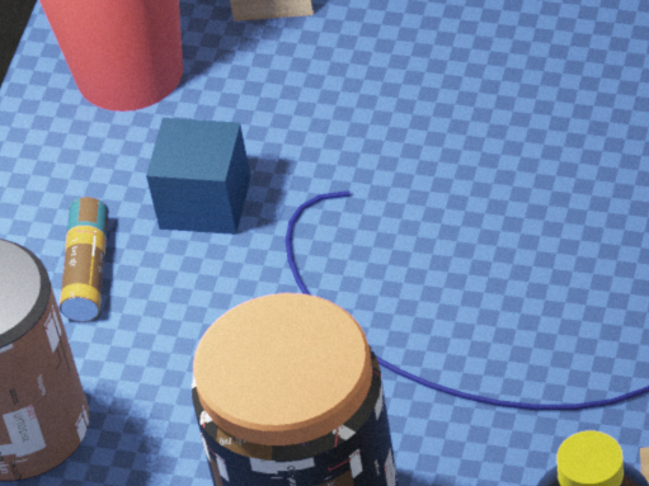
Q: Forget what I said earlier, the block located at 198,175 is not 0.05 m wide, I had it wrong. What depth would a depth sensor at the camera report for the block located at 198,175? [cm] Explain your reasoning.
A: Actual size ~ 5.7 cm
Edge pixels: (148, 172), (249, 179)
Size in the image = sqrt((249 - 148)**2 + (179 - 172)**2) = 101 px
Focal length ~ 2780 px
Depth = focal length * actual size / size in the image = 2780 * 5.7 / 101 = 156.9 cm
